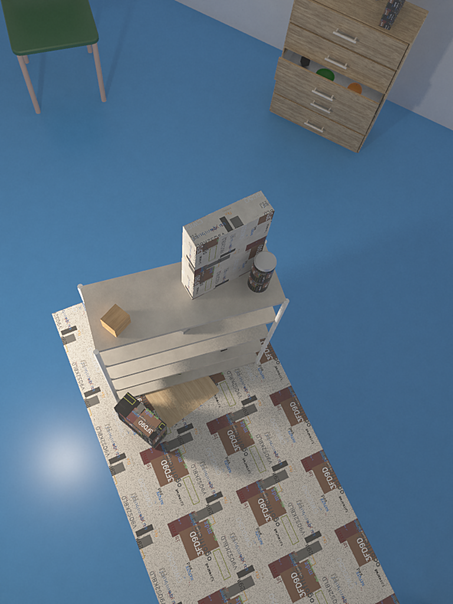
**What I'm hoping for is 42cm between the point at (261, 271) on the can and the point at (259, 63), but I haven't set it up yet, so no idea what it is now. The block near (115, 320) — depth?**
130.4cm

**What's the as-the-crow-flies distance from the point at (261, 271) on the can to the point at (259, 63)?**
265cm

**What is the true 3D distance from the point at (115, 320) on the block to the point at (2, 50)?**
283cm

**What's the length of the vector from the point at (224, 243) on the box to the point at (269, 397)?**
84cm

